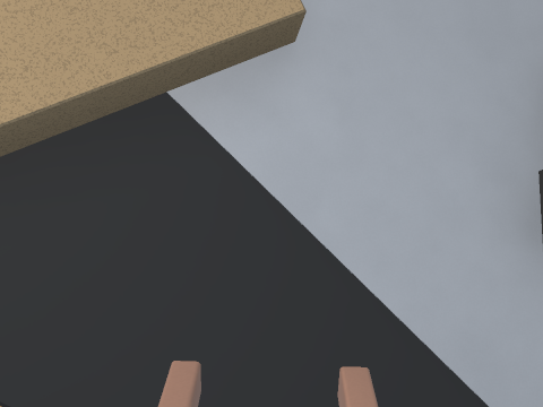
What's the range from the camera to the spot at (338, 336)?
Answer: The camera is 23.9 cm from the spot at (338, 336).
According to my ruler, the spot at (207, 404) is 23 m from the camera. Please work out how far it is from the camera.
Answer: About 22.6 cm, going by the photo. Is 23 m a typo?
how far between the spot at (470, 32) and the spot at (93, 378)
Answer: Just about 24.6 cm.
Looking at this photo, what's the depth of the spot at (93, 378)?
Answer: It's about 22.2 cm away.
